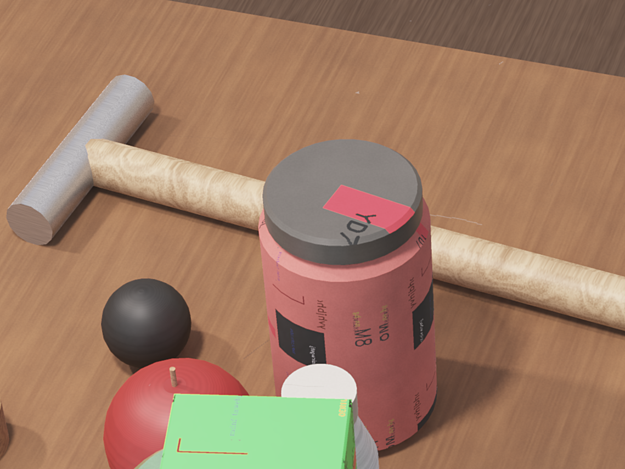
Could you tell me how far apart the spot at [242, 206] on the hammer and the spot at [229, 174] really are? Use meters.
0.021 m

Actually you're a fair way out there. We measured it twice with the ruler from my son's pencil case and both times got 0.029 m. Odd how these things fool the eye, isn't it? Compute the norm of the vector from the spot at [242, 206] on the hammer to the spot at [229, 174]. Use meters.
0.029 m

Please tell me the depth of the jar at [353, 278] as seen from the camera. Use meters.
1.388 m

